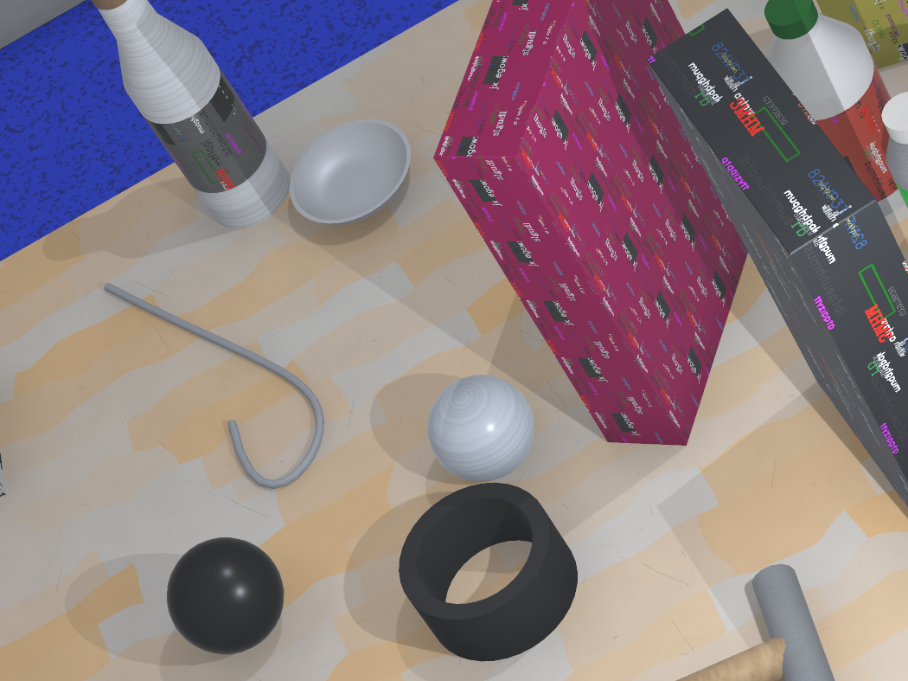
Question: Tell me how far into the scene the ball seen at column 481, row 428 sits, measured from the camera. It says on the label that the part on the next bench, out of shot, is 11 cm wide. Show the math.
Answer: True size ≈ 6.5 cm
Endpoints: (436, 457), (524, 399)
Apparent size = √((524 − 436)² + (457 − 399)²) = 105 px
Focal length ≈ 3850 px
Distance = focal length × true size / apparent size = 3850 × 6.5 / 105 = 238.3 cm
